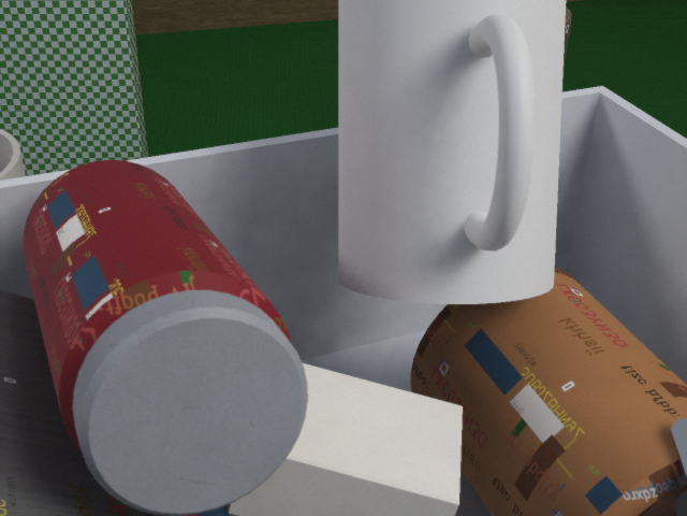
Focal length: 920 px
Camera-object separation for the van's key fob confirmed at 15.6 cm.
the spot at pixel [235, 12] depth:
354.4 cm
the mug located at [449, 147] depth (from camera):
29 cm
